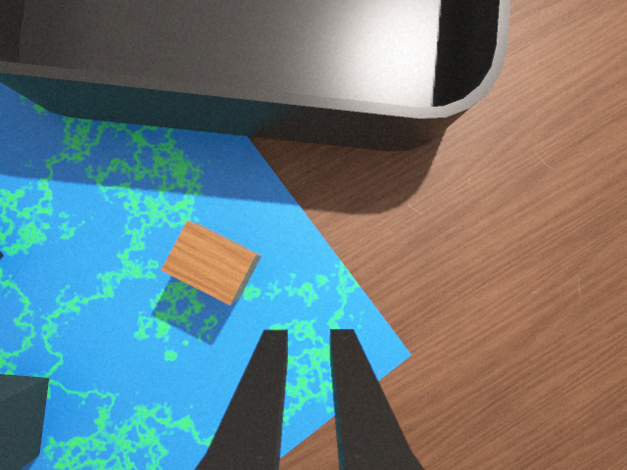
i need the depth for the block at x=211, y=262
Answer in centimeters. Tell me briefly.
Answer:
Roughly 22.8cm from the viewpoint.
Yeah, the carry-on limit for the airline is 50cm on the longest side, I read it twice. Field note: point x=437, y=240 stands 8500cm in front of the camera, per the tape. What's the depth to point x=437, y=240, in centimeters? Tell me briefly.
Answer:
8500cm can't be right. It looks like about 28.1cm.
